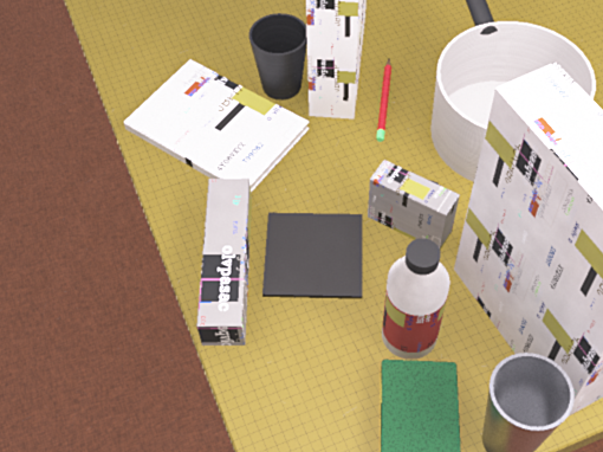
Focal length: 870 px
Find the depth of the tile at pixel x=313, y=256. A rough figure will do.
93 cm.
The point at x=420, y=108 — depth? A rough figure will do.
105 cm.
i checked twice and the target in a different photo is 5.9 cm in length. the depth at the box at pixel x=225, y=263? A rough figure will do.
88 cm.
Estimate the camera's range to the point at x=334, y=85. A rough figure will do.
100 cm.
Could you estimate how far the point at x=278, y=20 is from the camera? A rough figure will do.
103 cm.
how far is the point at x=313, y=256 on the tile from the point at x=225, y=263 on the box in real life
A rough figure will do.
10 cm.
